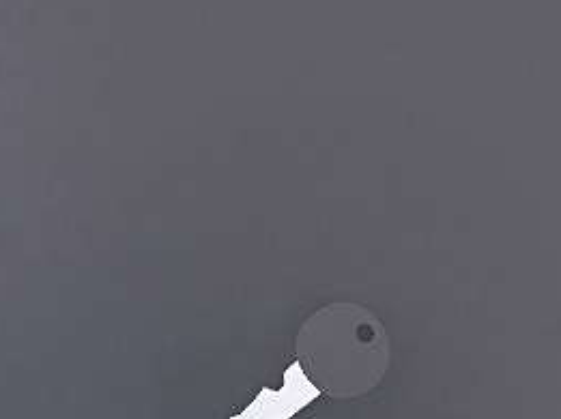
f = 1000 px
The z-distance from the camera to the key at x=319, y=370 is 22.1 cm.
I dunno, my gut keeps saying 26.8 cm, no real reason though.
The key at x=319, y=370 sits 22.1 cm from the camera.
